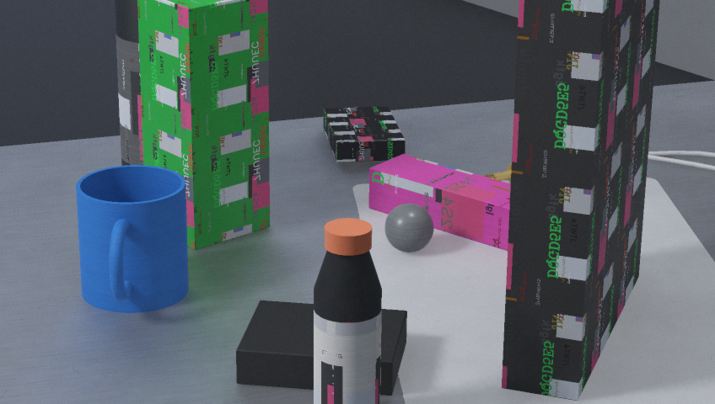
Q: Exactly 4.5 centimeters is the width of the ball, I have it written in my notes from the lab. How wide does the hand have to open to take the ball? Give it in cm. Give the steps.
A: Actual size ~ 4.5 cm (your figure)
Answer: 4.5 cm
